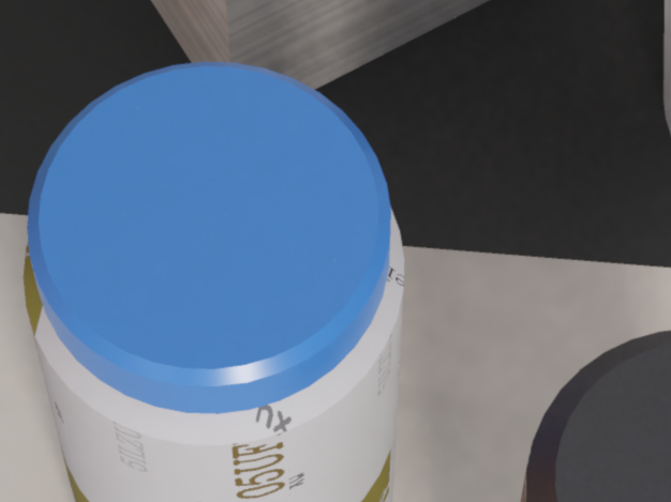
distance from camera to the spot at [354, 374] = 0.43 m
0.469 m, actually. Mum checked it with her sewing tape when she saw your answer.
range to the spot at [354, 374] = 0.469 m
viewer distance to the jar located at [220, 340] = 0.449 m
